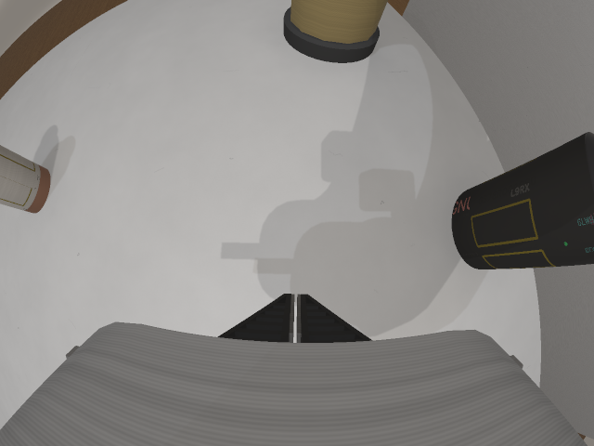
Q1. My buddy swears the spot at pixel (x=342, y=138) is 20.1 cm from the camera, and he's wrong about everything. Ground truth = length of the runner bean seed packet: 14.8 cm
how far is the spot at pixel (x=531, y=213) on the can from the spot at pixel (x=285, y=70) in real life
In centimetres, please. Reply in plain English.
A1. Around 19.8 cm.

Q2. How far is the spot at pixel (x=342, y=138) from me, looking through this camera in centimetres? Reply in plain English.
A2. I'd say 16.6 cm.

